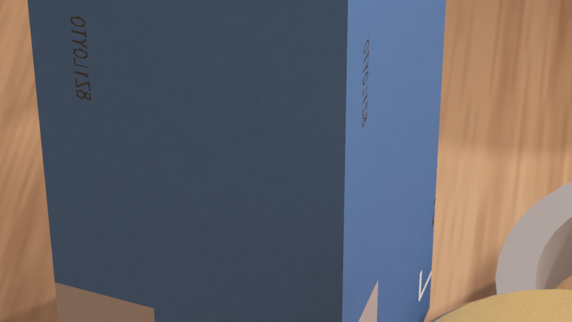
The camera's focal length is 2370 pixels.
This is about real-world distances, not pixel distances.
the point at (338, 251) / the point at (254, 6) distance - 2.7 inches
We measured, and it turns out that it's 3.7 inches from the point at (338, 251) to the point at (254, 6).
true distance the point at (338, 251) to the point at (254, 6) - 3.7 inches
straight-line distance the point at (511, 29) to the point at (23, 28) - 8.3 inches
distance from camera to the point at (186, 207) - 29.5 inches
